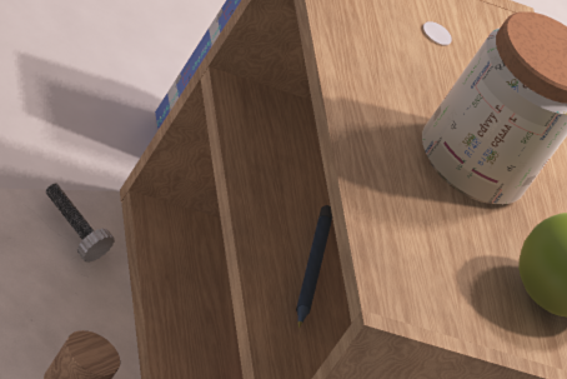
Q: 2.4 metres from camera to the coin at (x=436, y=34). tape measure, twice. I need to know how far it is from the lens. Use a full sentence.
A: Seen from the camera, the coin at (x=436, y=34) lies at a depth of 2.4 metres.
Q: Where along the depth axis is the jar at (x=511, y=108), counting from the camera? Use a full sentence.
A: The depth of the jar at (x=511, y=108) is 2.22 metres.
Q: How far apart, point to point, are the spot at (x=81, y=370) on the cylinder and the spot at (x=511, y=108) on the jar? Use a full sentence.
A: The vector from the spot at (x=81, y=370) on the cylinder to the spot at (x=511, y=108) on the jar has a length of 0.37 metres.
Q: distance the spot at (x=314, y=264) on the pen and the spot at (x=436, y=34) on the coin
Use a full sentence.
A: As the crow flies, the spot at (x=314, y=264) on the pen to the spot at (x=436, y=34) on the coin is 0.2 metres.
